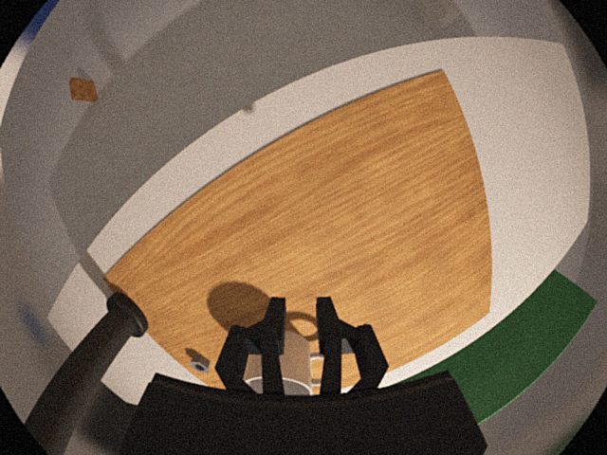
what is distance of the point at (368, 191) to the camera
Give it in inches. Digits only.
8
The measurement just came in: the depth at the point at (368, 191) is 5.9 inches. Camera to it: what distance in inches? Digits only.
5.9
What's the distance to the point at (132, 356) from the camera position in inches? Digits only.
9.4
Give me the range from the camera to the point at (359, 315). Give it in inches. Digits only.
7.4
